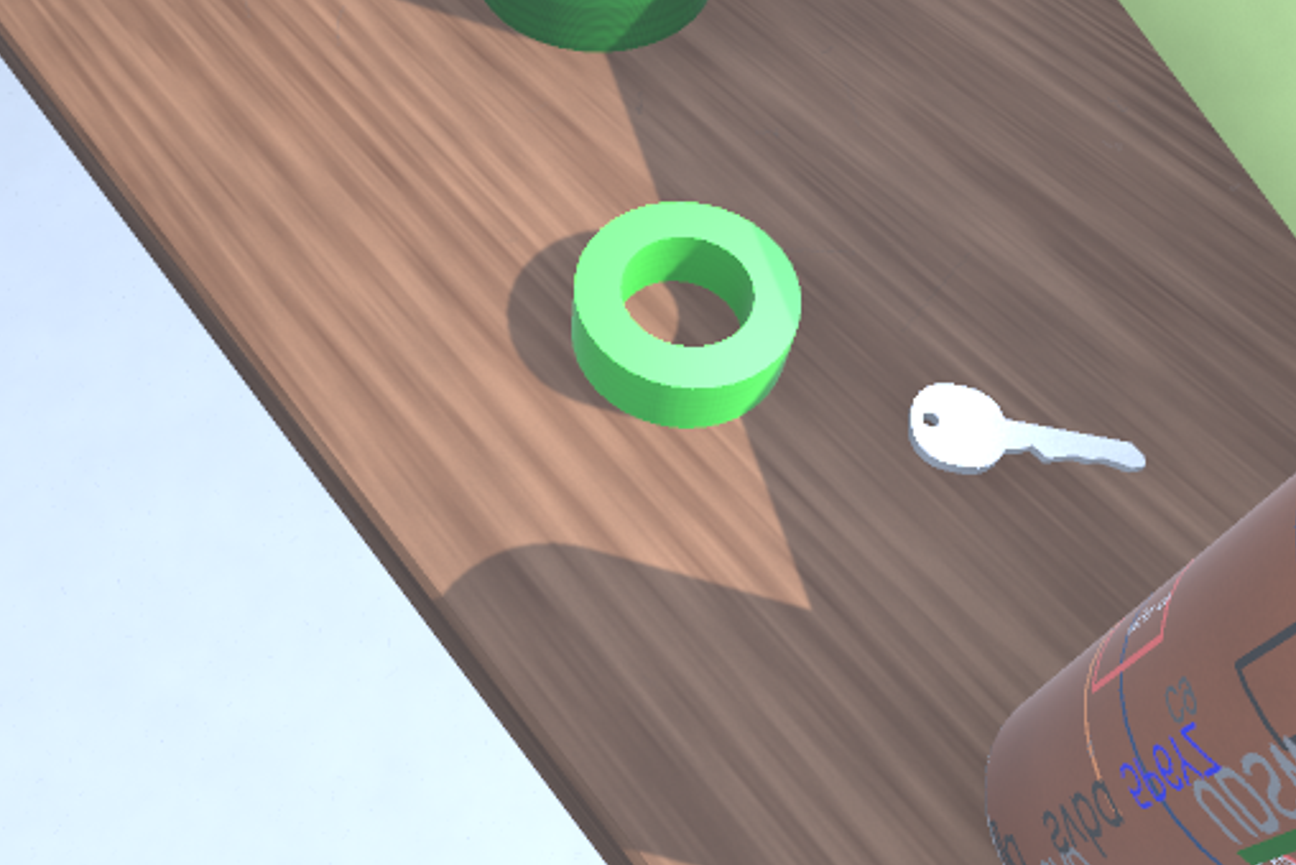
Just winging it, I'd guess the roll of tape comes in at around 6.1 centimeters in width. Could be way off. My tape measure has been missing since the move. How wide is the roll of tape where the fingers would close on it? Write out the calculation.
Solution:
Depth: about 28.5 cm
Opposite edges: (574, 297), (793, 333)
Size in pixels = sqrt((793 - 574)^2 + (333 - 297)^2) = 222 px
Focal length: about 1210 px
Real size = depth * size in pixels / focal length = 28.5 * 222 / 1210 = 5.2 cm
